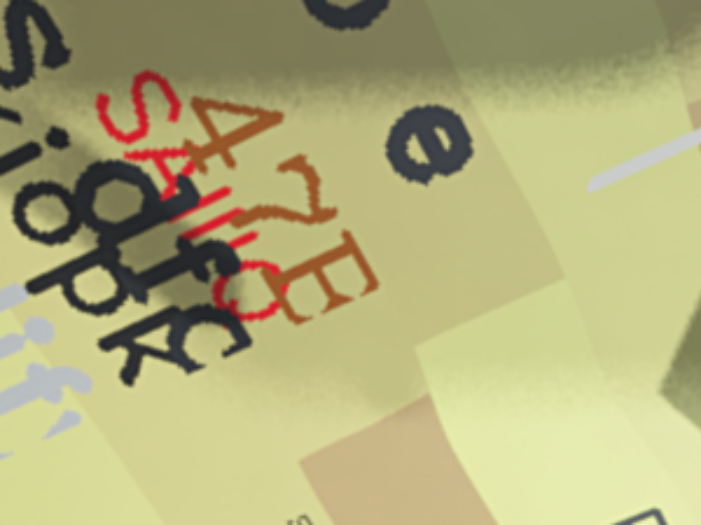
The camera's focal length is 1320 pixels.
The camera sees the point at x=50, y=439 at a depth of 7.3 inches.
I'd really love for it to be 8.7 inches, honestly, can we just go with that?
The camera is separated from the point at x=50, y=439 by 7.3 inches.
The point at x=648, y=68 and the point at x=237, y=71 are 1.9 inches apart.
